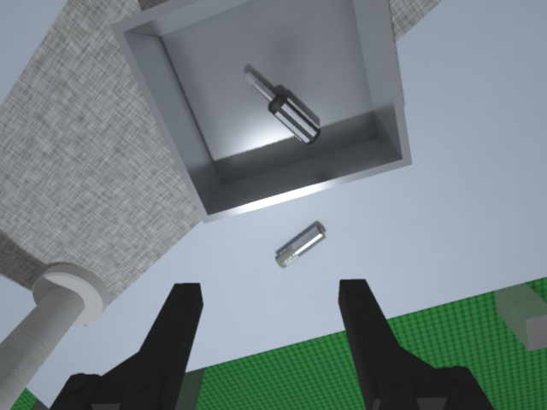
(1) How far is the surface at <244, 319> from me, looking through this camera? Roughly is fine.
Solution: Around 45 centimetres
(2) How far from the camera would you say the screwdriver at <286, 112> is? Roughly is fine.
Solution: Around 30 centimetres
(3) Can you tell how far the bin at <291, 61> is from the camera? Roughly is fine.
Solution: Around 30 centimetres
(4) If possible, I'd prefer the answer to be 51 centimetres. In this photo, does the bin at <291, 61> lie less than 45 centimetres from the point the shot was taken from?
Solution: Yes
